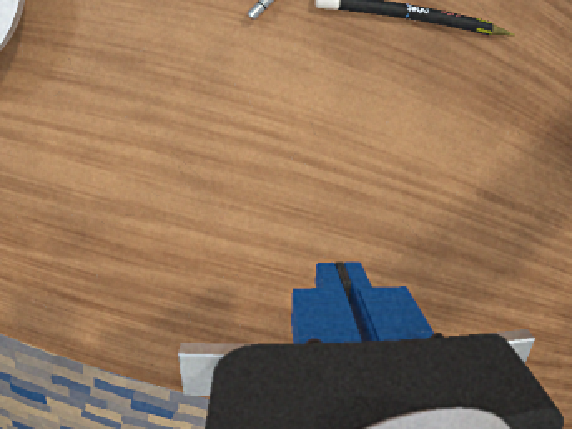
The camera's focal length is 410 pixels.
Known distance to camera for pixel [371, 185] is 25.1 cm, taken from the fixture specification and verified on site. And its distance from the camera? 25.1 cm
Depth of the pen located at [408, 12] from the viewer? 21.1 cm
